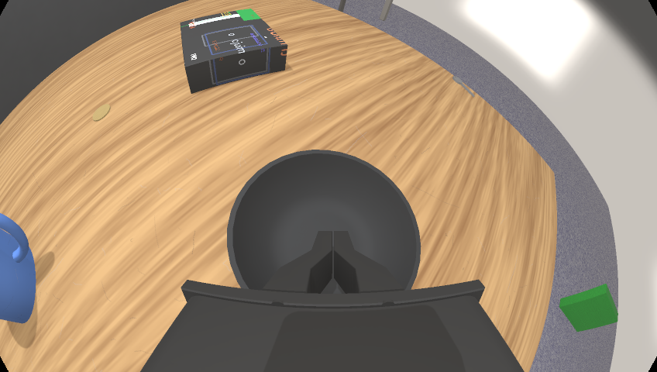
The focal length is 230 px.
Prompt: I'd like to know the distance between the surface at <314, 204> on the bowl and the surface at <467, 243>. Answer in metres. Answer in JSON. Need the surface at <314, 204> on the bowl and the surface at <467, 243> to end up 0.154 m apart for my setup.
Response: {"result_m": 0.13}

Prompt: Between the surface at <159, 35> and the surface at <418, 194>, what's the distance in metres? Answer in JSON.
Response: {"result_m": 0.423}

